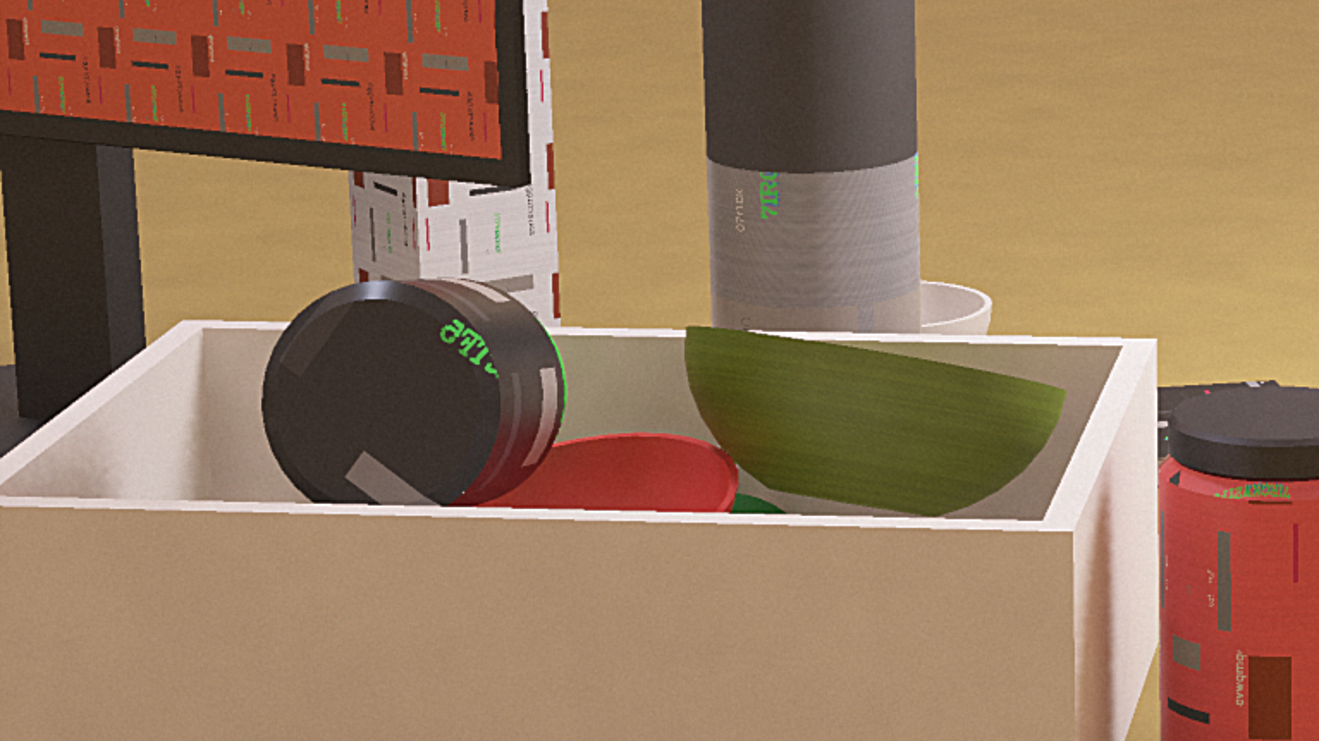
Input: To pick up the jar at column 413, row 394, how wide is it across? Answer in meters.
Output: 0.08 m
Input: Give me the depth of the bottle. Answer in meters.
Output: 1.83 m
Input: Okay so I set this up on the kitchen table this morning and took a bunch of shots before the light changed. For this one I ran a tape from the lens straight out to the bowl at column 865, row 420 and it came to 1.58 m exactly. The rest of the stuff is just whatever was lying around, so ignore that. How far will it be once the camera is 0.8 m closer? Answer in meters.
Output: 0.78 m
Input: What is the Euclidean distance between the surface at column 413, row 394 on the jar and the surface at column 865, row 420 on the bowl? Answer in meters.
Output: 0.16 m
